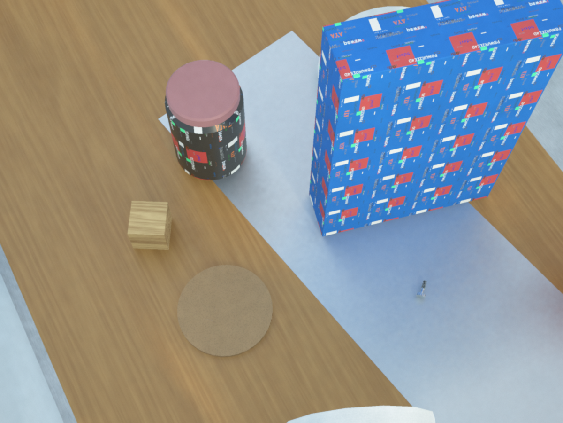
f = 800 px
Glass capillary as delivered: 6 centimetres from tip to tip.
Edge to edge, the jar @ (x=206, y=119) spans 7.9 centimetres.
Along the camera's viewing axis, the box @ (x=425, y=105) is 67.7 centimetres out.
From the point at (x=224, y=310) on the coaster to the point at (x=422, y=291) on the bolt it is 20.9 centimetres.
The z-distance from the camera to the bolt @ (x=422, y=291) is 84.1 centimetres.
